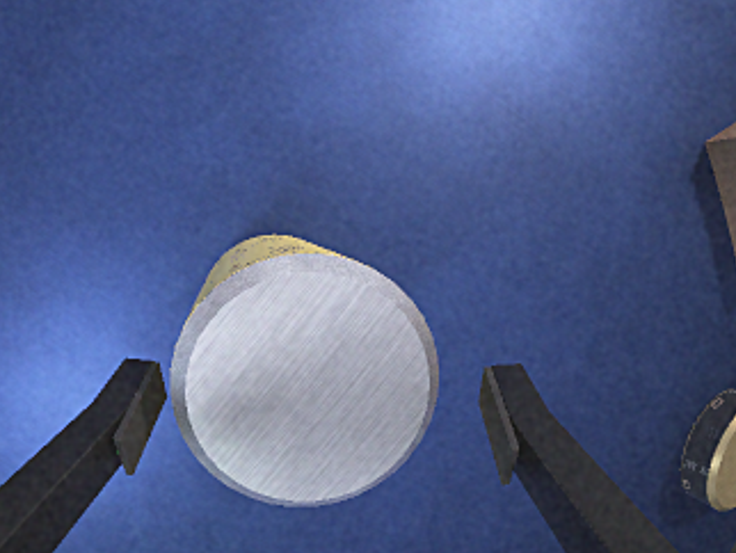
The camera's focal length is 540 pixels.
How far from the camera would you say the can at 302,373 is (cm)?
Approximately 12.2 cm
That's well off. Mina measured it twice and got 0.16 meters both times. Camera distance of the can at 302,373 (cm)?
16 cm
